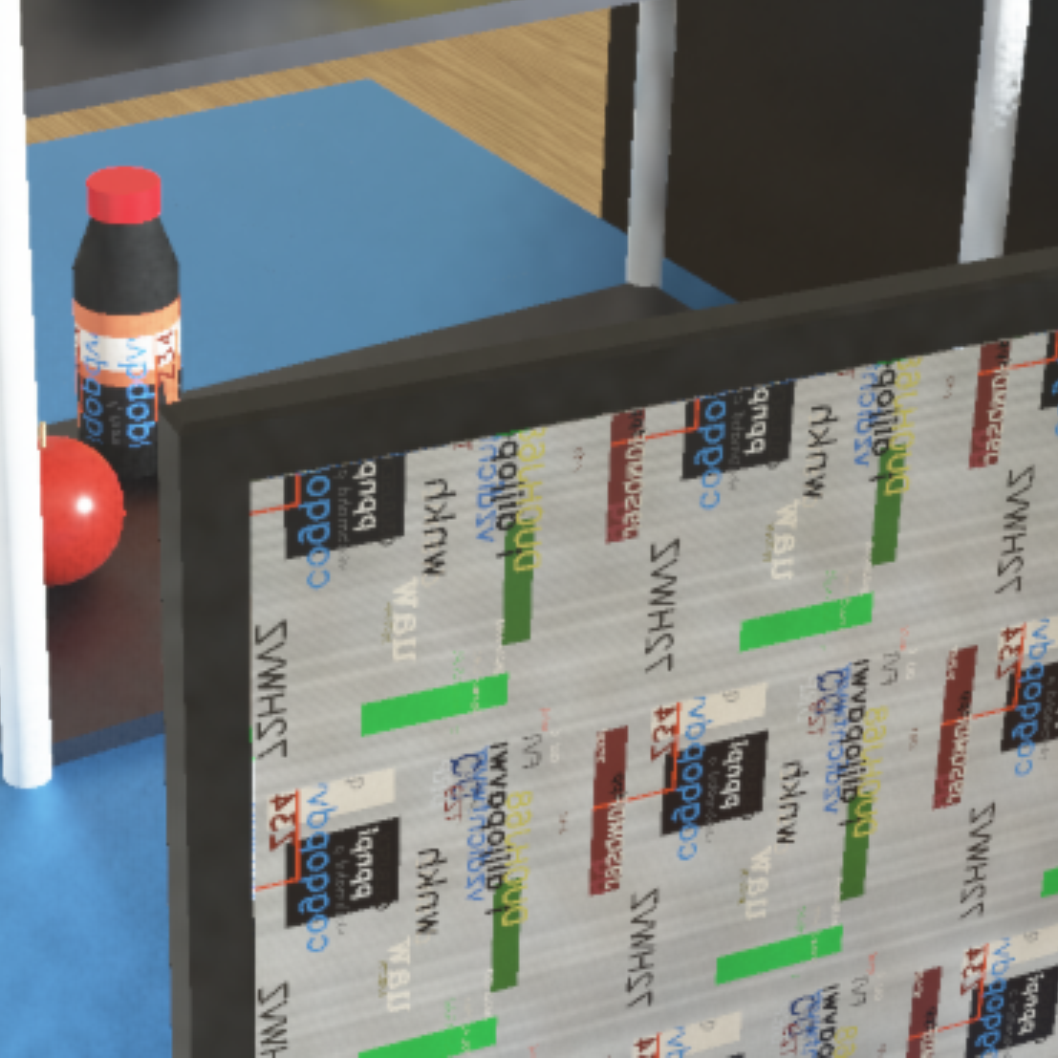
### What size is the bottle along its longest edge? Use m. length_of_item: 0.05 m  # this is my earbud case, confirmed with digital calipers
0.13

